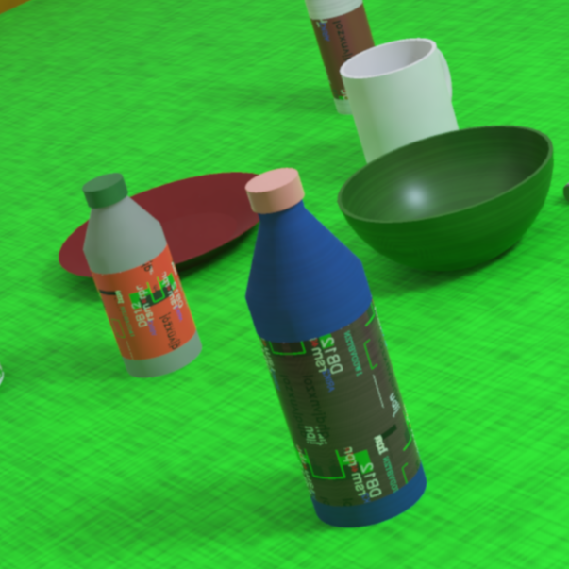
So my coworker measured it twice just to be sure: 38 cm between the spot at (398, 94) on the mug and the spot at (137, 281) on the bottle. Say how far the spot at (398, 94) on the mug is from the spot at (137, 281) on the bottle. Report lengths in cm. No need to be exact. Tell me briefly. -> 38 cm
